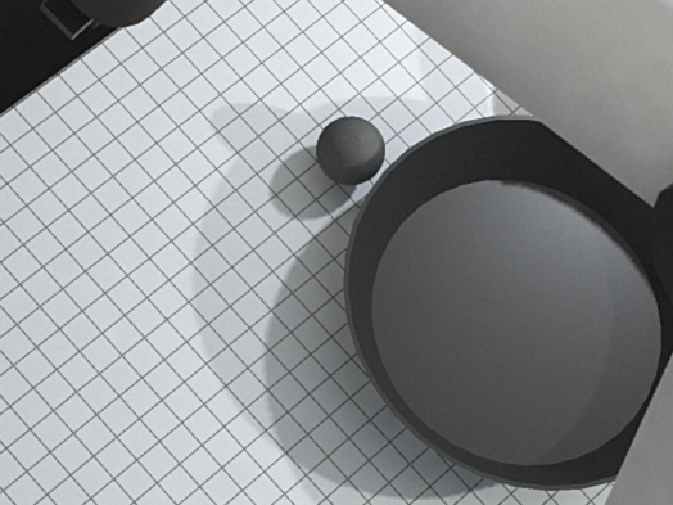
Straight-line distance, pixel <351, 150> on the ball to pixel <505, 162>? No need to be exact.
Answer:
11 centimeters
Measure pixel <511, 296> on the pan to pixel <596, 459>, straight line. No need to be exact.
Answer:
12 centimeters
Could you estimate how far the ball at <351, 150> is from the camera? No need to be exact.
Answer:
153 centimeters
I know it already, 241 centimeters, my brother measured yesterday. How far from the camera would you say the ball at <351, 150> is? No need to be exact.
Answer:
241 centimeters
